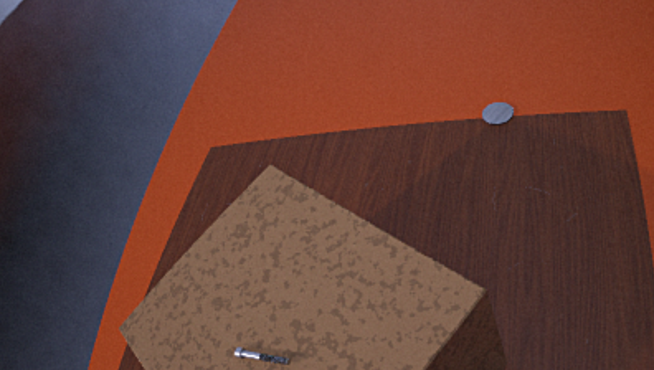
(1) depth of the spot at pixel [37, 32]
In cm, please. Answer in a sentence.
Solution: Seen from the camera, the spot at pixel [37, 32] lies at a depth of 66.8 cm.
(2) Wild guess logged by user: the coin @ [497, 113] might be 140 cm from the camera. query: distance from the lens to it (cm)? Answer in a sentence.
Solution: The range from the camera to the coin @ [497, 113] is 35.1 cm.
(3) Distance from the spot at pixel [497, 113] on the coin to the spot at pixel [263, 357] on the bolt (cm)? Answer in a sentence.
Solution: Measured in 3D, the distance from the spot at pixel [263, 357] on the bolt to the spot at pixel [497, 113] on the coin is 25.2 cm.
